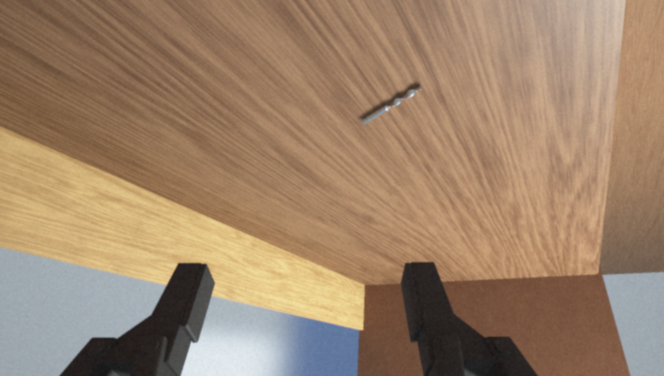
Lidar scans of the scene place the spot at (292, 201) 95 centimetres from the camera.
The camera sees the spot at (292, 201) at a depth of 95 centimetres.
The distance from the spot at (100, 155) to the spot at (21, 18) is 38 centimetres.
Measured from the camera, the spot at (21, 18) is 47 centimetres away.
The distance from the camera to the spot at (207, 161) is 79 centimetres.
